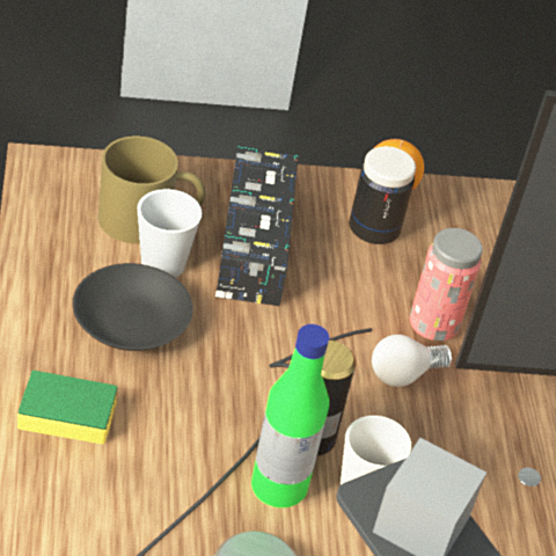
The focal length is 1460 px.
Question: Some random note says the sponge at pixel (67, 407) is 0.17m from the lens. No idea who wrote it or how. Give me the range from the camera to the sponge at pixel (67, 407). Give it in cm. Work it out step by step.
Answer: Actual size: about 6.3 cm
Opposite edges: (61, 436), (72, 378)
Apparent size = sqrt((72 - 61)^2 + (436 - 378)^2) = 59 px
Distance = focal length * actual size / apparent size = 1460 * 6.3 / 59 = 155.9 cm
